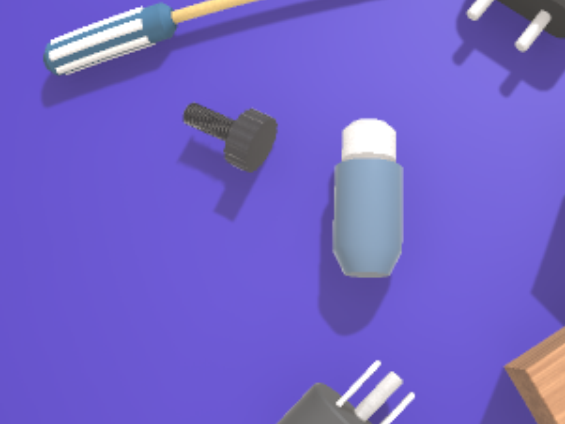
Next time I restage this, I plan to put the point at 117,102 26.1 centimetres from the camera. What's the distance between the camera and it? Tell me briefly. 21.8 centimetres, roughly.
